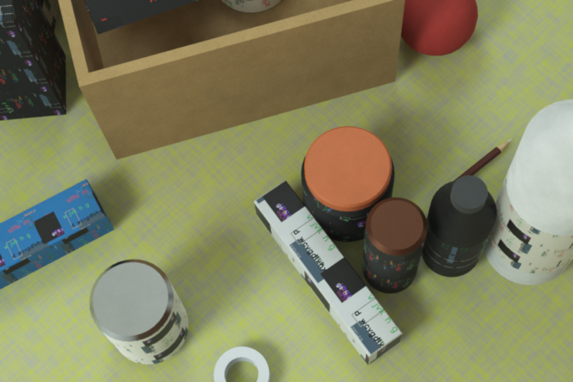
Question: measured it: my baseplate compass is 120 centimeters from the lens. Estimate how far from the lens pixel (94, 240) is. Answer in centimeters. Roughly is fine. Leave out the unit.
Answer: 106

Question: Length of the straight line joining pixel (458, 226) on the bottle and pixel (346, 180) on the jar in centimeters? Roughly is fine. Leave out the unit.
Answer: 11

